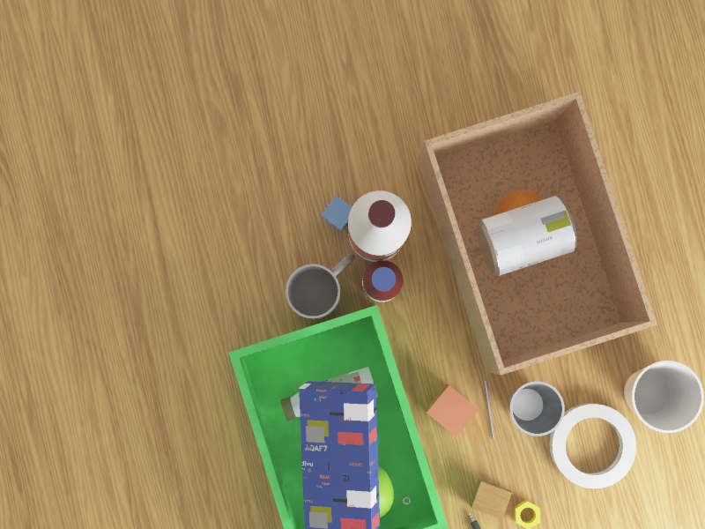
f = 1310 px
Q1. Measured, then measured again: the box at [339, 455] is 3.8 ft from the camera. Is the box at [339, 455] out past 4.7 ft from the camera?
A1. Nope.

